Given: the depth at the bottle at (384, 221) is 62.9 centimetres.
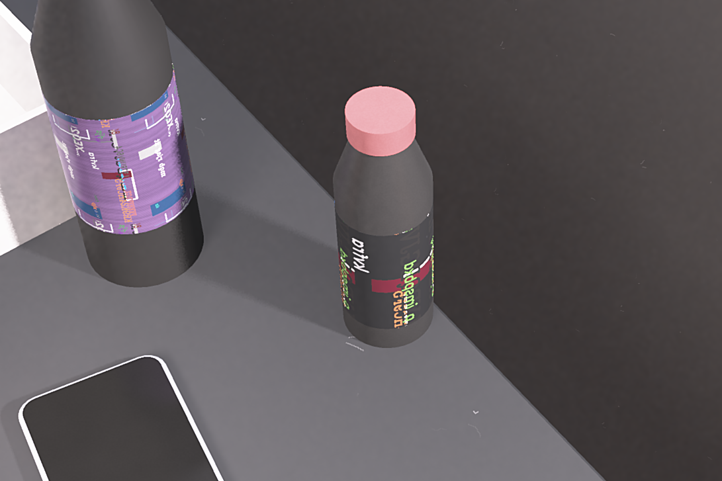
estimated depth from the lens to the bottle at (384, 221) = 62.9 centimetres.
